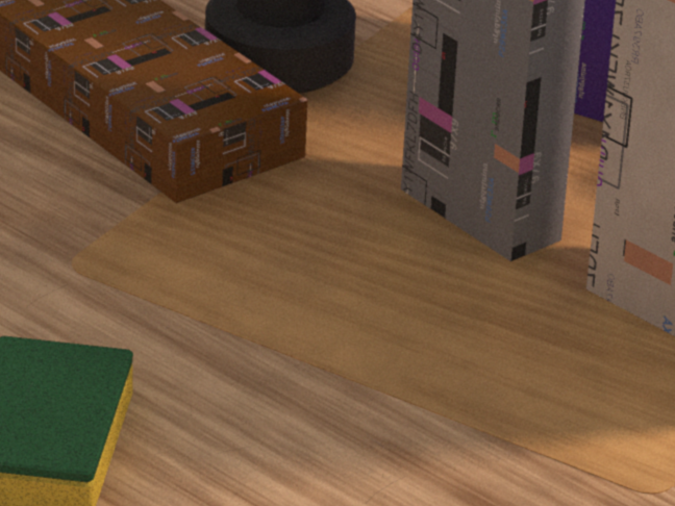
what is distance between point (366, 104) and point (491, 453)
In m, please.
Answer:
0.33
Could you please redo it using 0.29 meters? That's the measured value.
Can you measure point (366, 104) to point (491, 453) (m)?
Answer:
0.29
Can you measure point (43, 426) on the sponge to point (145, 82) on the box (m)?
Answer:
0.27
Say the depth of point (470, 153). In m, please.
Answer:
1.37
